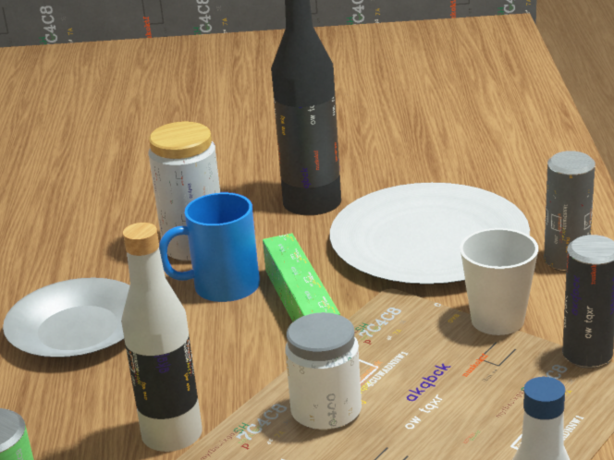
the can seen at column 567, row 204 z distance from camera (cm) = 145
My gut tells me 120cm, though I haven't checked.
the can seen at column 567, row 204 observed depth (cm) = 145
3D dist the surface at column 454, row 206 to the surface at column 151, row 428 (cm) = 55
